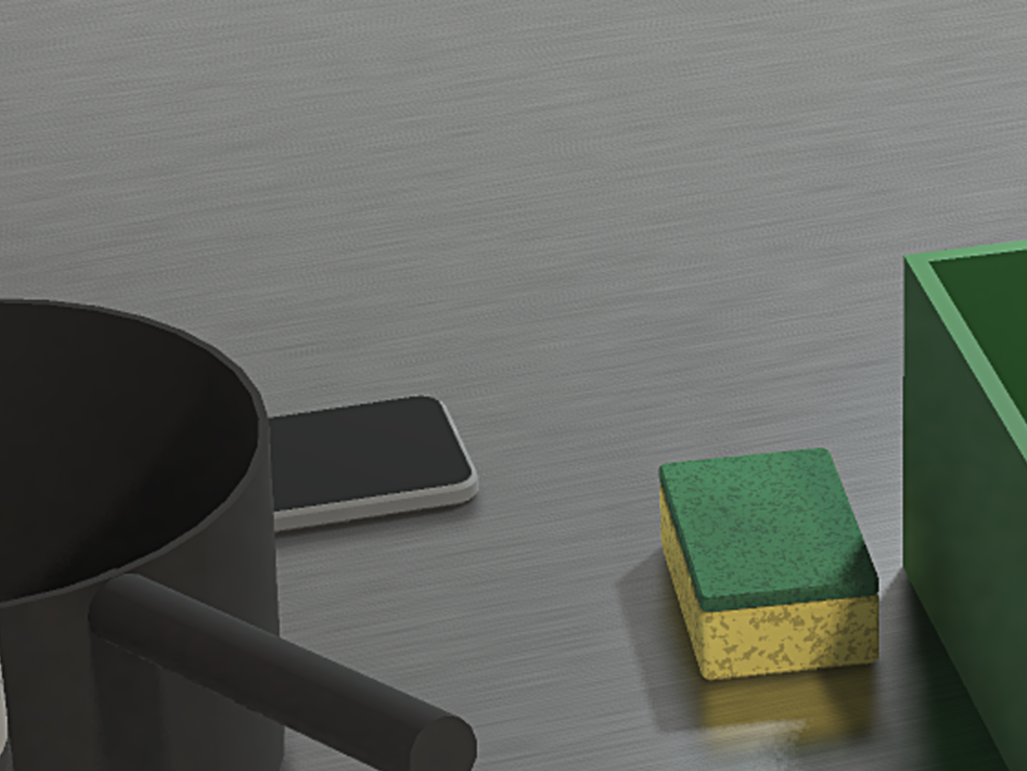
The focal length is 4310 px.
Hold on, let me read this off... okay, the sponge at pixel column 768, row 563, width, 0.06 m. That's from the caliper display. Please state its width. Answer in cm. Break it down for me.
Actual size = 6.0 cm, as given
There's nothing to calculate: the width is 6.0 cm.
